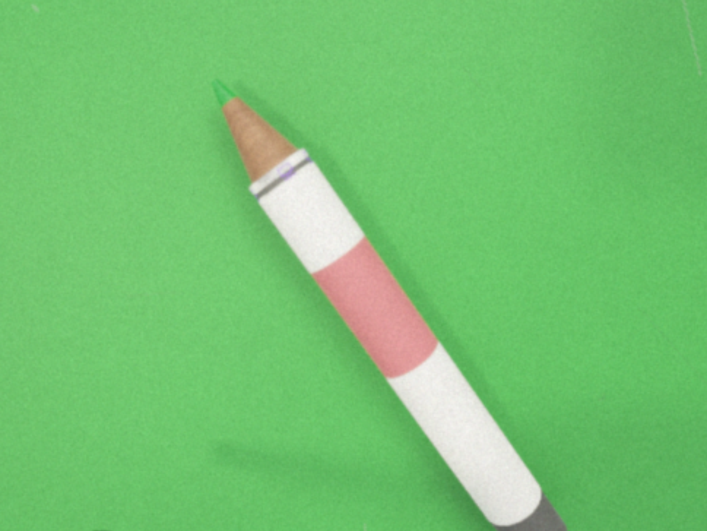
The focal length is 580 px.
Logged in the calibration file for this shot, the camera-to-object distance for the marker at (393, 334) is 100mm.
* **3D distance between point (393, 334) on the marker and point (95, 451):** 65mm
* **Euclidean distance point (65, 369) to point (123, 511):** 32mm
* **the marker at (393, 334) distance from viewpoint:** 100mm
